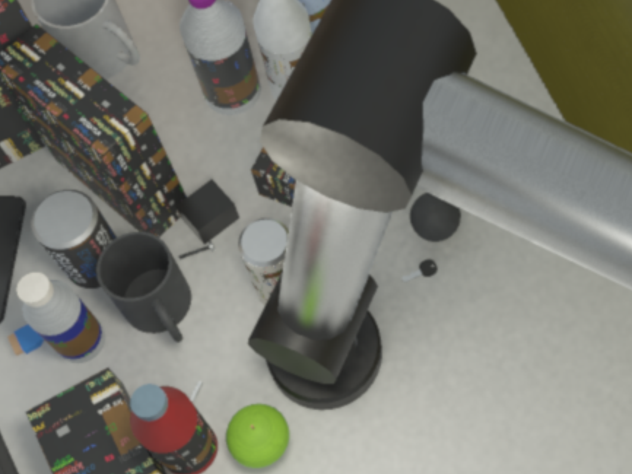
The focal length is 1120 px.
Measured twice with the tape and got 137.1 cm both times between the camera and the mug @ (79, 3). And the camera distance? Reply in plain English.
Measured from the camera, the mug @ (79, 3) is 137.1 cm away.
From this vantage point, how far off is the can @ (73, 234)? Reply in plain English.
The can @ (73, 234) has a depth from the camera of 116.3 cm.
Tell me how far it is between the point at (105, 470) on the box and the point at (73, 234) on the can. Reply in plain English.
Between the point at (105, 470) on the box and the point at (73, 234) on the can, the distance is 23.3 cm.
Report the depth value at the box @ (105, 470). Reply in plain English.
The camera is separated from the box @ (105, 470) by 112.6 cm.
